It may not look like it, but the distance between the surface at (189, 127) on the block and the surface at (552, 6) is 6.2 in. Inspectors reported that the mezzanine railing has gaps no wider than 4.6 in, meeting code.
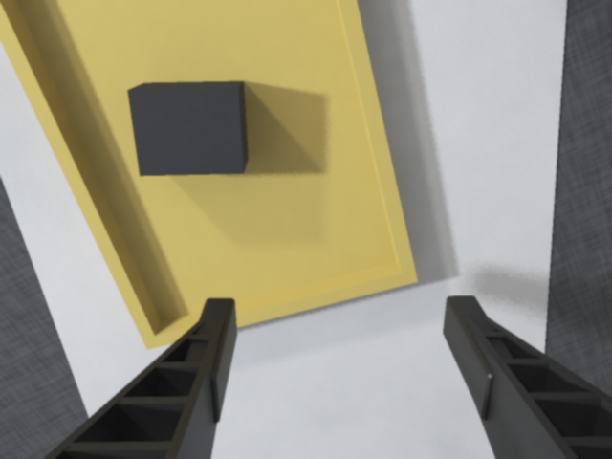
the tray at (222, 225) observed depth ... 9.6 in.
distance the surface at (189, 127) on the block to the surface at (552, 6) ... 6.2 in.
